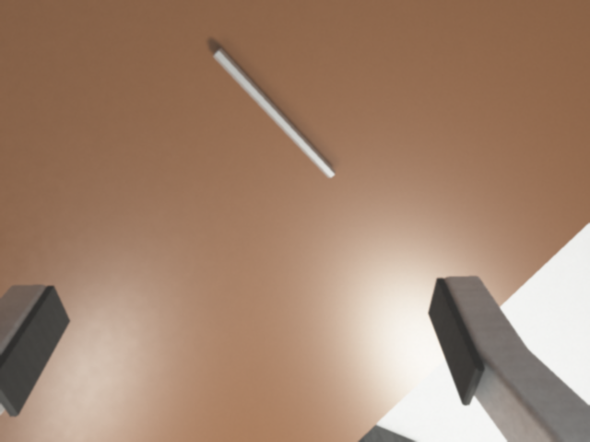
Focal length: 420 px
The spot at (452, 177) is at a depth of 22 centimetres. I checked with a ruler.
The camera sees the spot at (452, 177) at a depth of 22 centimetres.
